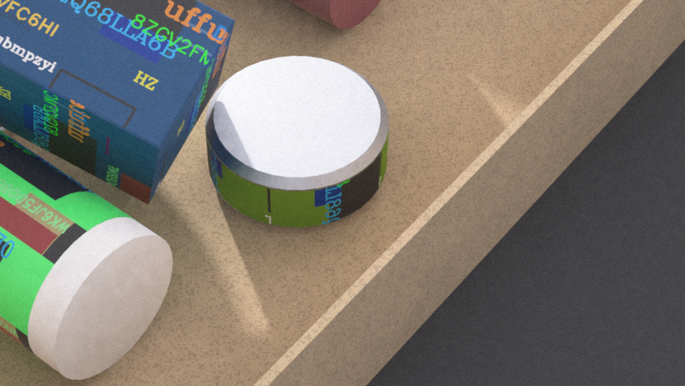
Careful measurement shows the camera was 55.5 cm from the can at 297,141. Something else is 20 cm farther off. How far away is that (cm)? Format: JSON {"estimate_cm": 75.5}
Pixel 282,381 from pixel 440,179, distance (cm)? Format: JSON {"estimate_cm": 15.7}
